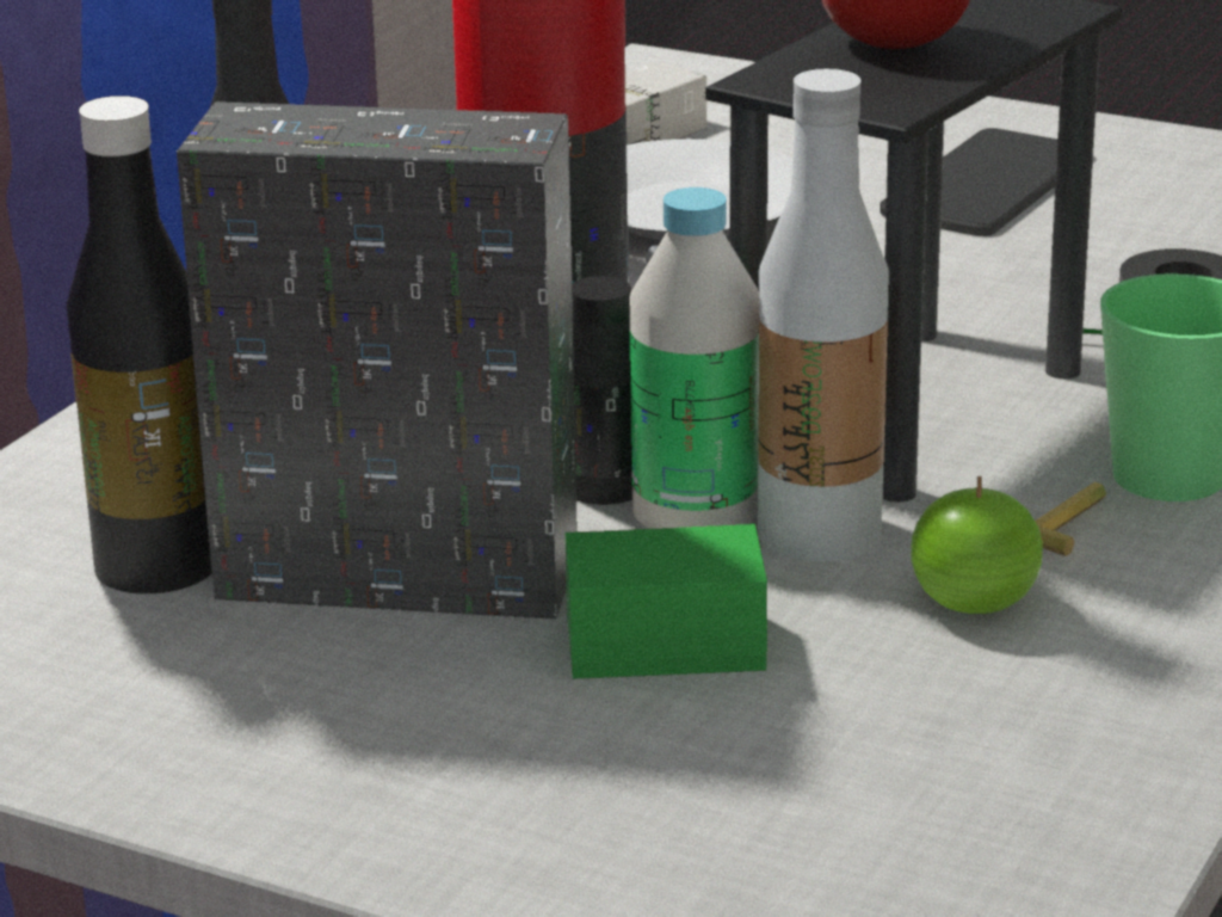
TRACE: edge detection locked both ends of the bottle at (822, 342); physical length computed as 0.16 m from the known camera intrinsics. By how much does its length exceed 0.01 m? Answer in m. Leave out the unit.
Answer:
0.15
